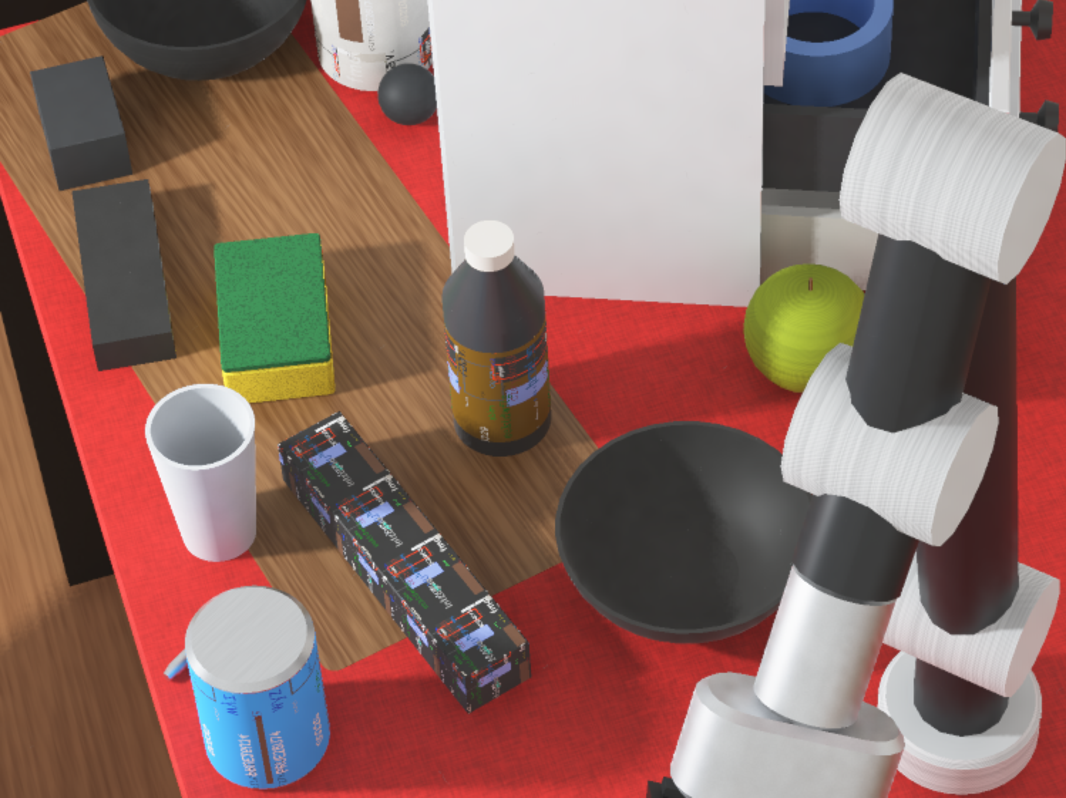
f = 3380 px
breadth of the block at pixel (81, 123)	0.05 metres
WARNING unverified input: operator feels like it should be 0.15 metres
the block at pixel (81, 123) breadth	0.05 metres
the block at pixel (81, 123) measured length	0.09 metres
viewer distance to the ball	2.3 metres
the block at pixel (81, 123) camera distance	2.28 metres
